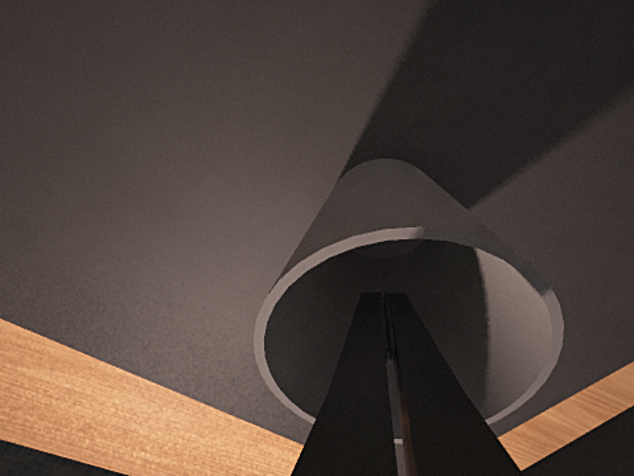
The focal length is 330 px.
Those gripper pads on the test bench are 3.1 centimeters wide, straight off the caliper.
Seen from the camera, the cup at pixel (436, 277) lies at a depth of 15.7 centimeters.
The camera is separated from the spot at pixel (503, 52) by 13.5 centimeters.
